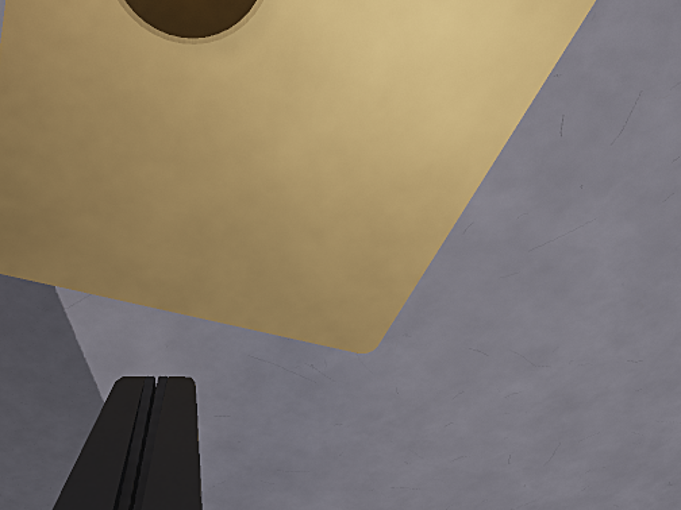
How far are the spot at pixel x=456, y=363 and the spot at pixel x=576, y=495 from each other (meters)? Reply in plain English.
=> It comes to 0.295 m.
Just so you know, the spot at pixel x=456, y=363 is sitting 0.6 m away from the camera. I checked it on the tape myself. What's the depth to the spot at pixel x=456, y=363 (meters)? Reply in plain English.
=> The depth is 0.6 m.
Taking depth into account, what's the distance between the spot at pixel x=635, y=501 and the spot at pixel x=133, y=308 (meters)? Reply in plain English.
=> I get 0.64 m.
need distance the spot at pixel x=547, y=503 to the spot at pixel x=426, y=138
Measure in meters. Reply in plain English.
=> It comes to 0.524 m.
